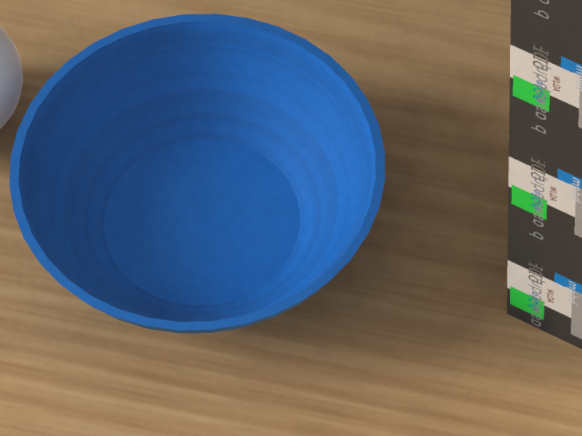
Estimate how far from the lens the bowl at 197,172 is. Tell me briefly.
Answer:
Its depth is about 1.43 m.
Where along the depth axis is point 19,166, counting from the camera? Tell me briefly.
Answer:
1.39 m, roughly.
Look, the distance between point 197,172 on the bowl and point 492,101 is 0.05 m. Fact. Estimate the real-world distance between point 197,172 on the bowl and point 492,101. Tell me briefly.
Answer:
0.05 m
